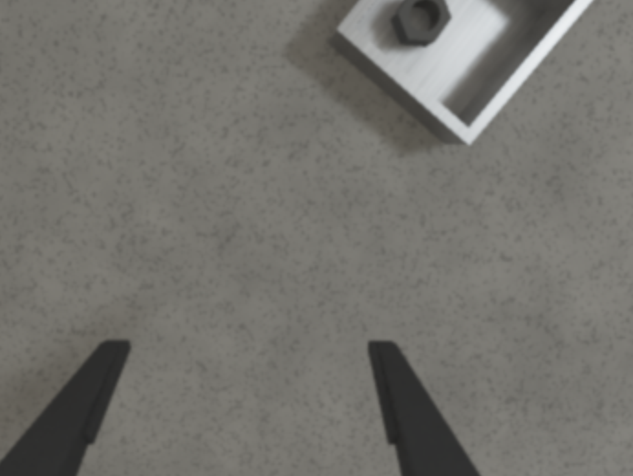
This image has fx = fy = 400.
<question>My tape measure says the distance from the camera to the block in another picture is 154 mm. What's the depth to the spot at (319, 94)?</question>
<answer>about 222 mm</answer>
